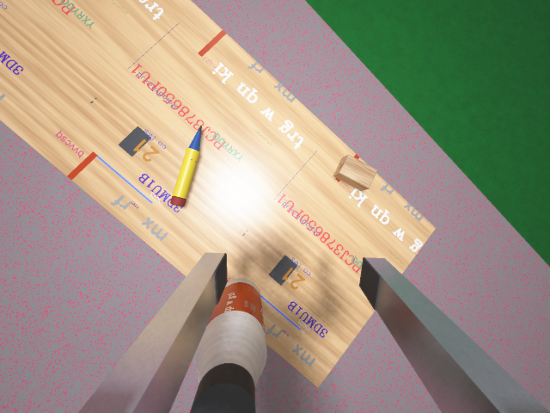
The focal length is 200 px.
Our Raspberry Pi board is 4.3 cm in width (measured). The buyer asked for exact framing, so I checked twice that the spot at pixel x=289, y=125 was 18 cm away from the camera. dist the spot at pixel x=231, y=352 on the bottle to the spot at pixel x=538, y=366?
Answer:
~31.2 cm
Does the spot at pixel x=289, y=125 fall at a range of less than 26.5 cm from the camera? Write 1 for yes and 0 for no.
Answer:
1
